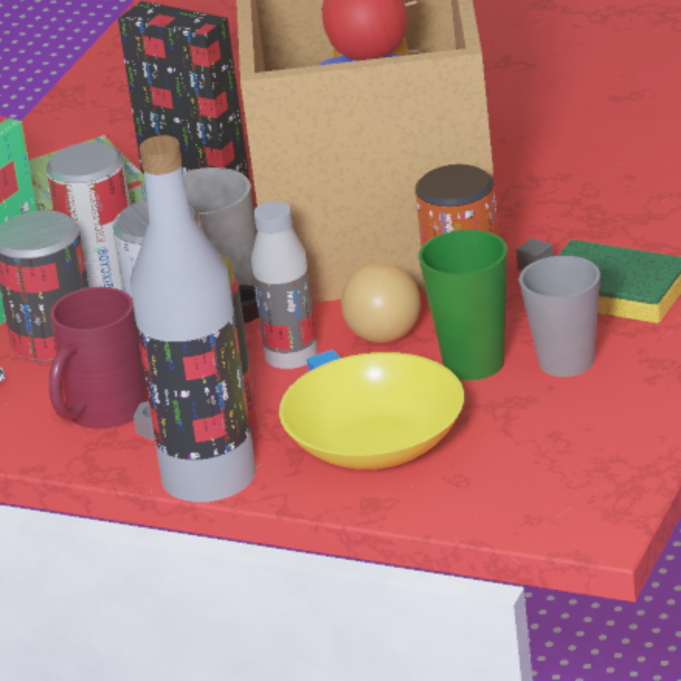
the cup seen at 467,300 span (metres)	0.12
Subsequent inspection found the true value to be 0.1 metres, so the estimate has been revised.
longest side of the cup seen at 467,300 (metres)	0.1
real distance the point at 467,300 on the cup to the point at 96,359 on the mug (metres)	0.25
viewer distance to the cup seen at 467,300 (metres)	2.29
